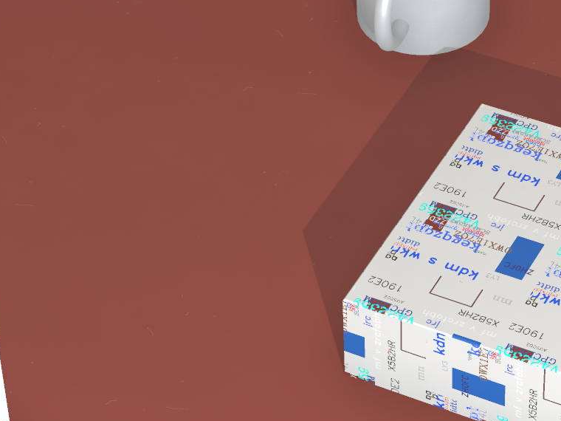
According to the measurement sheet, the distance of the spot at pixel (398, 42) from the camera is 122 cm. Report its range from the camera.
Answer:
The depth is 122 cm.
